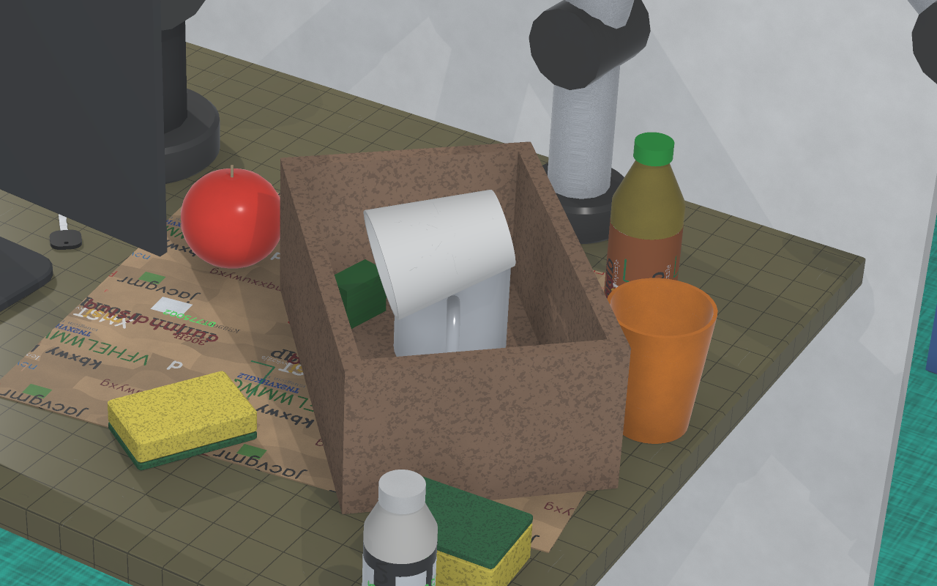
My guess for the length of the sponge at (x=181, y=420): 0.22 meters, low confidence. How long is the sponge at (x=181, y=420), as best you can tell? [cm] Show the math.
Depth ~ 173.8 cm
Edge pixels: (115, 437), (248, 401)
Span in pixels = sqrt((248 - 115)**2 + (437 - 401)**2) = 138 px
Focal length ~ 2400 px
Actual span = depth * span in pixels / focal length = 173.8 * 138 / 2400 = 10.0 cm
